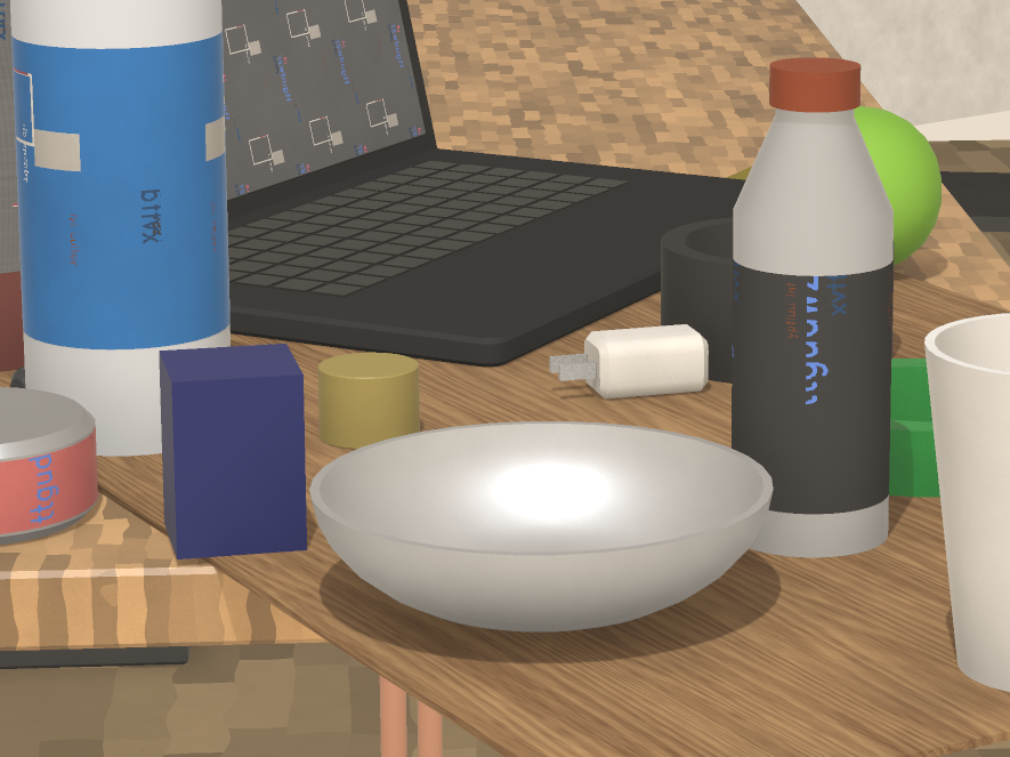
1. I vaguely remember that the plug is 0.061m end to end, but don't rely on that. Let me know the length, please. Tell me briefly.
0.062m end to end.
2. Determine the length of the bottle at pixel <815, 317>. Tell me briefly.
0.165m, roughly.
